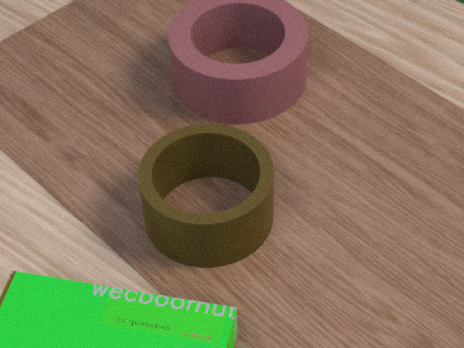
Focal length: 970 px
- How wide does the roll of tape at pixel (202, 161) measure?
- I'd say 3.6 in.
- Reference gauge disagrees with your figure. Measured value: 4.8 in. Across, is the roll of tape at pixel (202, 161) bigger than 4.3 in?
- Yes
